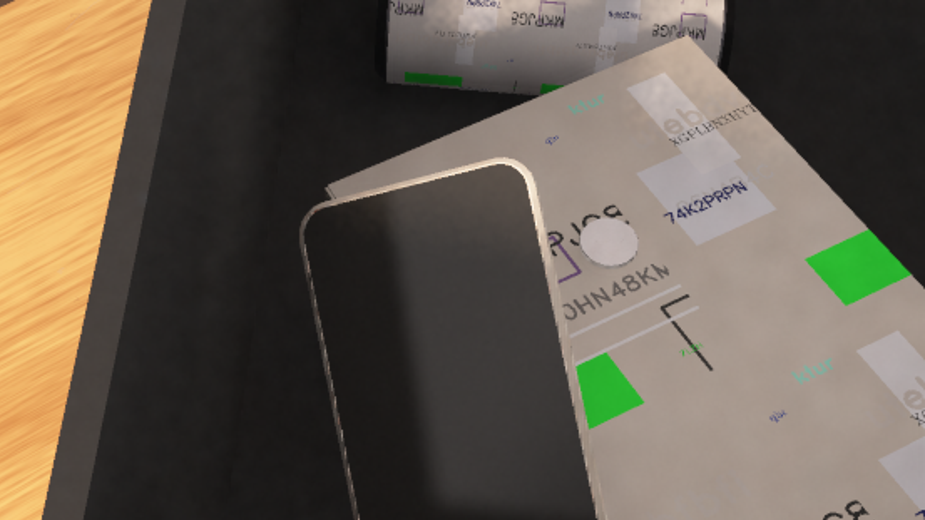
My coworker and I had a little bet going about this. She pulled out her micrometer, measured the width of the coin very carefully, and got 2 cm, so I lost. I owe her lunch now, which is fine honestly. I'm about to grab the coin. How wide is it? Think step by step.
Physical size = 2.0 cm (from the question)
Answer: 2.0 cm
